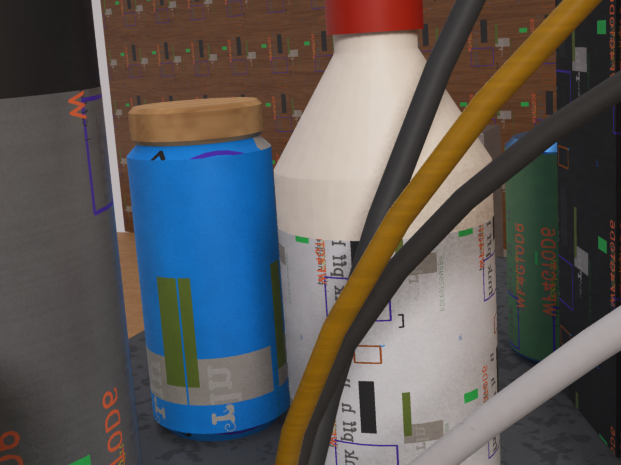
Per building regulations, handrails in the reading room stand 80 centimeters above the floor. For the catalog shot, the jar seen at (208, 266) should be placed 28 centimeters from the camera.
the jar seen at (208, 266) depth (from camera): 38.2 centimeters
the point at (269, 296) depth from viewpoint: 40 centimeters
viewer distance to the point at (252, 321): 39.4 centimeters
